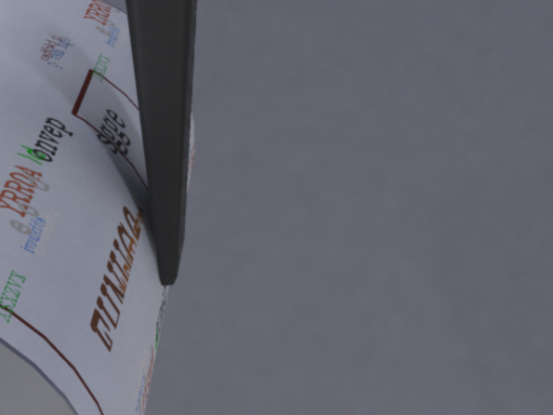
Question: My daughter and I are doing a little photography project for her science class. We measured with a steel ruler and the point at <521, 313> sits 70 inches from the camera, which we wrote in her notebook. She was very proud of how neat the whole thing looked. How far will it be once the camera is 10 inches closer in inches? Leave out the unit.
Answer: 60

